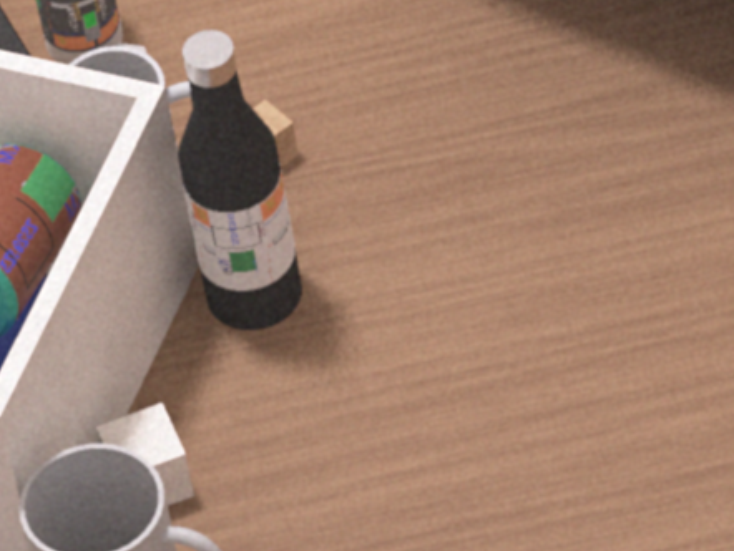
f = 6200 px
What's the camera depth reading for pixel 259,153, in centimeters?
371 cm, roughly.
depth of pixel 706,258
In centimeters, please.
Estimated at 382 cm.
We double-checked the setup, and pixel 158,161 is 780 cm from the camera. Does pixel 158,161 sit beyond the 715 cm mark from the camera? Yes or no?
Yes
